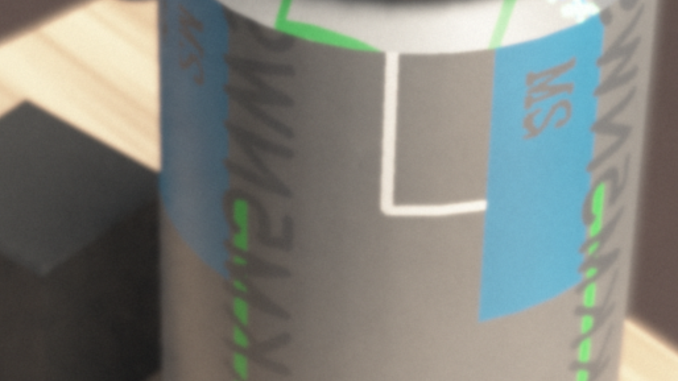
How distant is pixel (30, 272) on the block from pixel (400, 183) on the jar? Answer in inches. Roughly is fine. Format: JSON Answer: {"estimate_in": 4}
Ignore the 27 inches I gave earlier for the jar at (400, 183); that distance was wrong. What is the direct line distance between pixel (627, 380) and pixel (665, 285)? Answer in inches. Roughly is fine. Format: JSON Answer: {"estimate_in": 72}
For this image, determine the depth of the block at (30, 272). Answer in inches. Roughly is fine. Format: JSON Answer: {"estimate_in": 19}
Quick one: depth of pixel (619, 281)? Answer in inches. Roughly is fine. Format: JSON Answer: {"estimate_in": 17}
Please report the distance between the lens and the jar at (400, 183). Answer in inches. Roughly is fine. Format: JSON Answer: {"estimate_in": 16}
